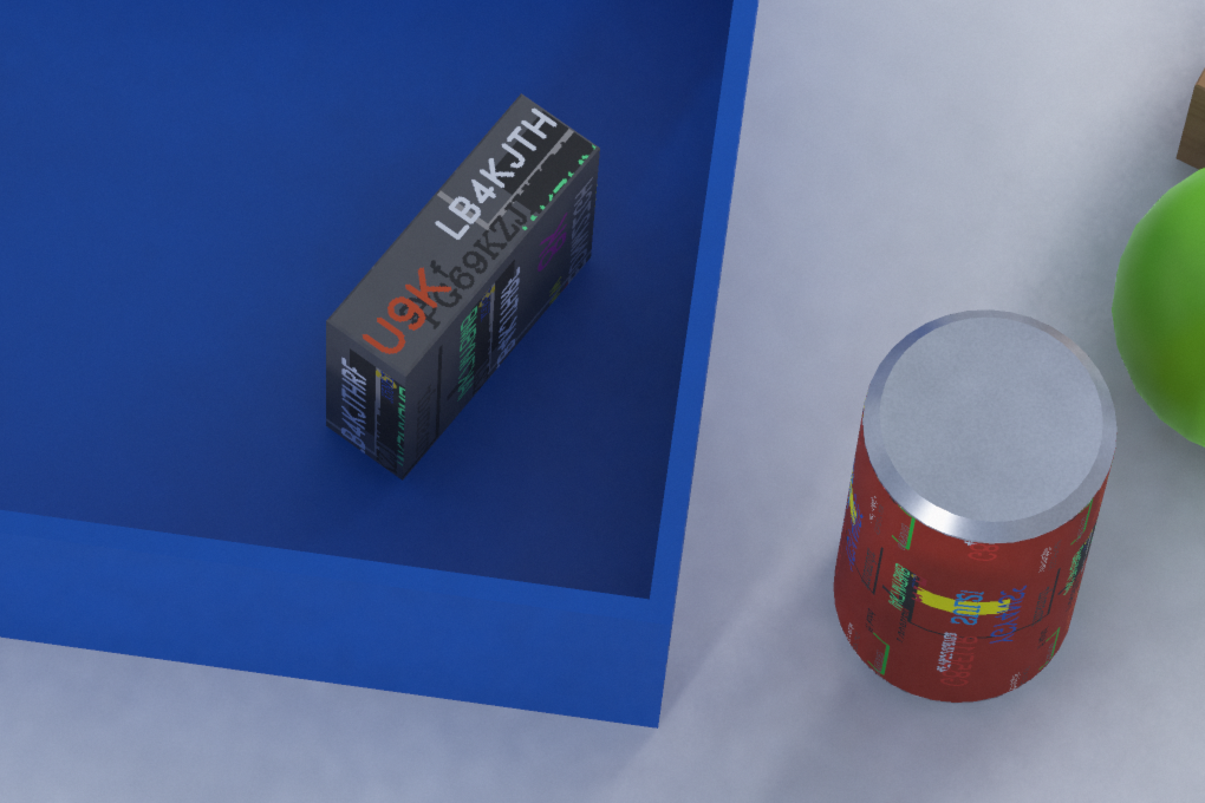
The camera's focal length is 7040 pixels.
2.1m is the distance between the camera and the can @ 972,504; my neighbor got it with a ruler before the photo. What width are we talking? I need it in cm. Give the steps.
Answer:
Depth = 210.0 cm (as stated)
Endpoints: (852, 475), (1092, 538)
Span in the image = √((1092 − 852)² + (538 − 475)²) = 248 px
Real span = depth × span in the image / focal length = 210.0 × 248 / 7040 = 7.4 cm
